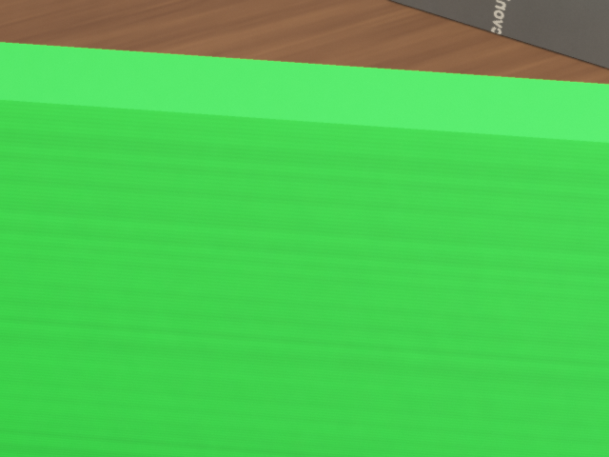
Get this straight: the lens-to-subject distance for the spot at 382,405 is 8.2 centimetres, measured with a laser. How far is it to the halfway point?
Going by the figure you gave, it's 4.1 centimetres.

